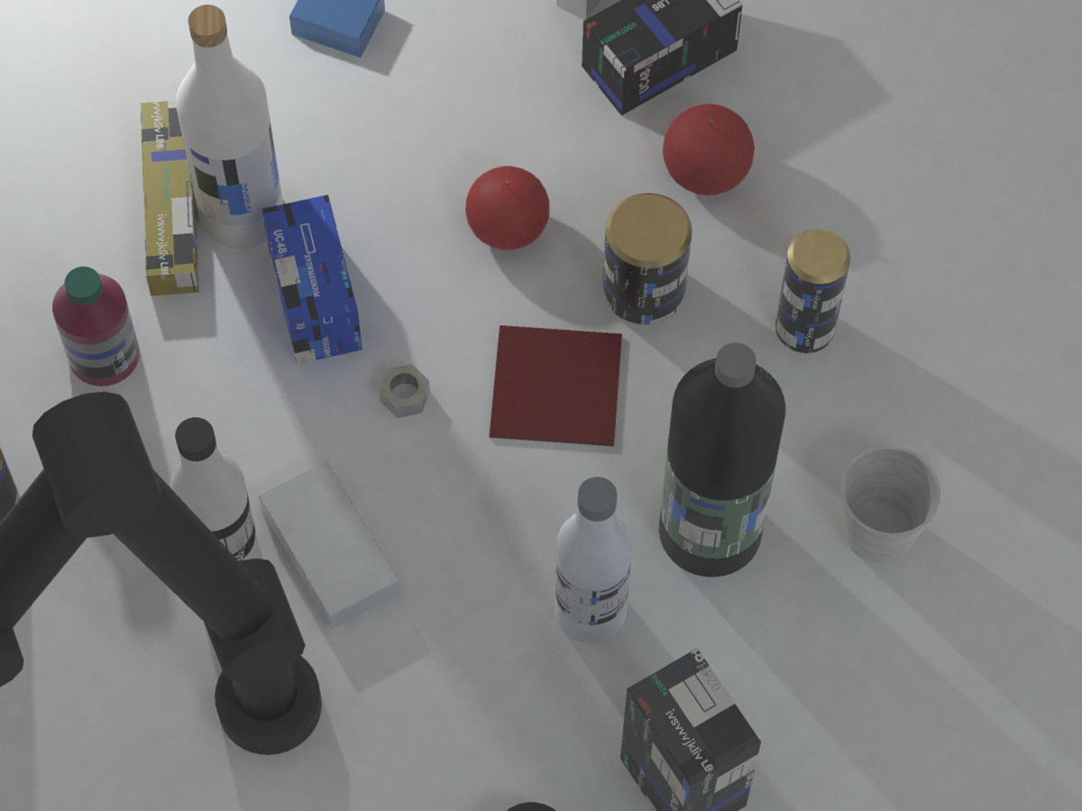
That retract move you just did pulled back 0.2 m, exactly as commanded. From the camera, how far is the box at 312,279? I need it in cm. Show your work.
Actual span ≈ 6.1 cm
Endpoints: (278, 287), (347, 270)
Apparent span = √((347 − 278)² + (287 − 270)²) = 71 px
Focal length ≈ 2700 px
Depth = focal length × actual span ÷ apparent span = 2700 × 6.1 ÷ 71 = 232.0 cm
